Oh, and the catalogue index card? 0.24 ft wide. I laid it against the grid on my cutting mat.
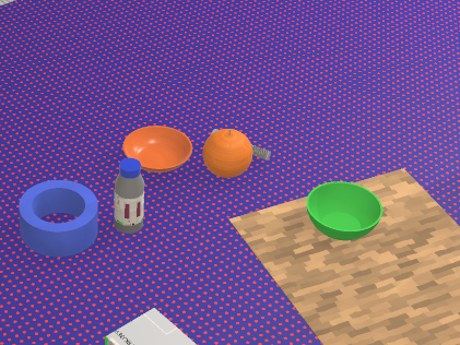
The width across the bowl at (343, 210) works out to 0.3 ft.
